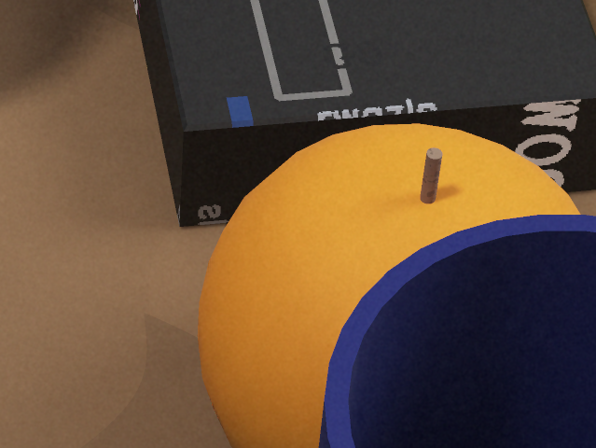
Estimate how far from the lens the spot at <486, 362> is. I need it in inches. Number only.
13.8
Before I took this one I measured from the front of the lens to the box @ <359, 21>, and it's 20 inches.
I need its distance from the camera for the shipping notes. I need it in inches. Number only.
20
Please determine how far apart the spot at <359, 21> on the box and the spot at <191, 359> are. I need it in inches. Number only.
3.1
